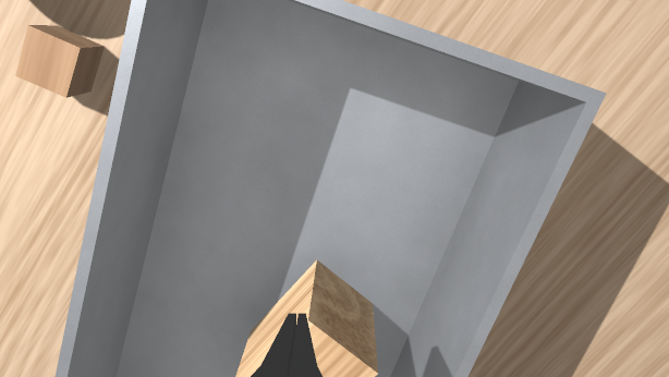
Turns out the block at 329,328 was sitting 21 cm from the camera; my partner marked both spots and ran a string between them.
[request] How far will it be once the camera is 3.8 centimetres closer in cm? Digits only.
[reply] 17.2
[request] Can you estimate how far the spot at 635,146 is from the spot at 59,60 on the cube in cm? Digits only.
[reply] 25.2
